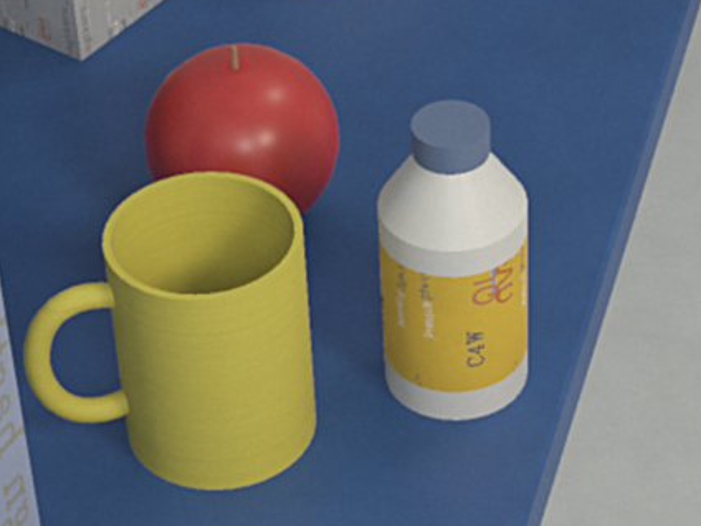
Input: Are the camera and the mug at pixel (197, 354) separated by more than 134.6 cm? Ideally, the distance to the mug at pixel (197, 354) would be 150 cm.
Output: No.
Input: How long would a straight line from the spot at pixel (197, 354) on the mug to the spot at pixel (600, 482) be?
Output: 125.4 cm.
